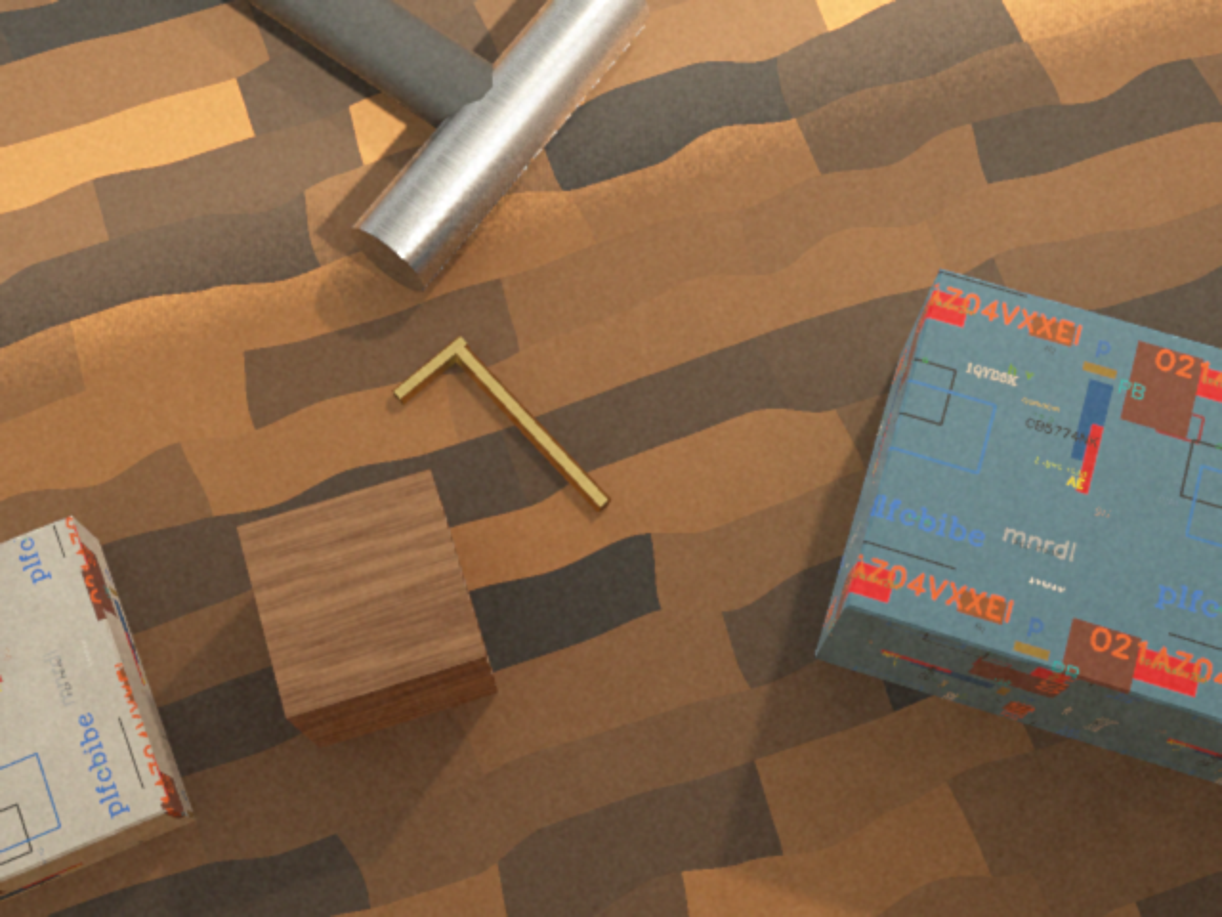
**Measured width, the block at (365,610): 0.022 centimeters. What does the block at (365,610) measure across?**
It looks closer to 5.1 centimeters, so I'd double-check that 0.022 centimeters.

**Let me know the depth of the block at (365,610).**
around 41.4 centimeters

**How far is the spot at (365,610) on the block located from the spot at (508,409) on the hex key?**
around 8.8 centimeters

